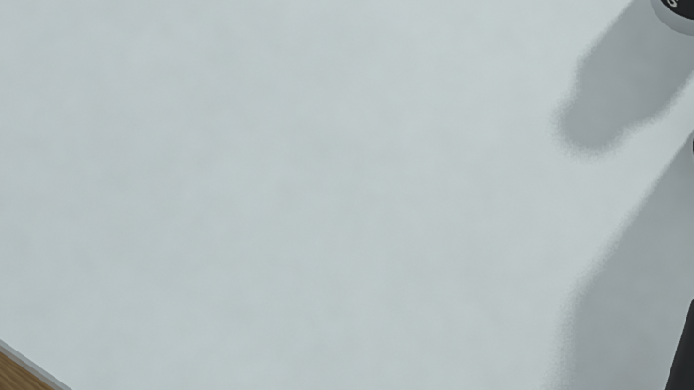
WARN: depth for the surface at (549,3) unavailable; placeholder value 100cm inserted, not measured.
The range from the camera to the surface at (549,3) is 74.5cm.
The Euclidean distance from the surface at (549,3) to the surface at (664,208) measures 12cm.
